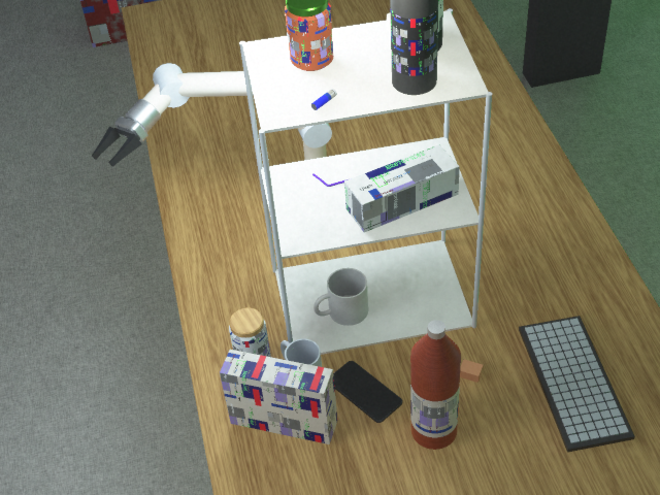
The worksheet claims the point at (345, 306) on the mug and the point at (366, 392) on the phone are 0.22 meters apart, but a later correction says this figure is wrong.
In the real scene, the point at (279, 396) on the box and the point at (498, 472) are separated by 0.43 meters, point to point.
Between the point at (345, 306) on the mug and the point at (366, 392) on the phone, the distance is 0.19 meters.
